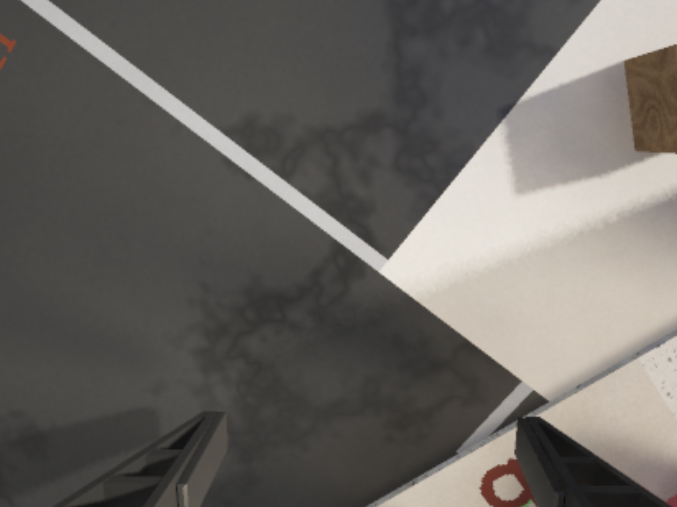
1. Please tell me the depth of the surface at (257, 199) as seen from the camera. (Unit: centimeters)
11.5 cm
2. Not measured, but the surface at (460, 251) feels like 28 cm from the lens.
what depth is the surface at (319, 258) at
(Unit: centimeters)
11.7 cm
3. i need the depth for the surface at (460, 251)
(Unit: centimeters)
11.4 cm
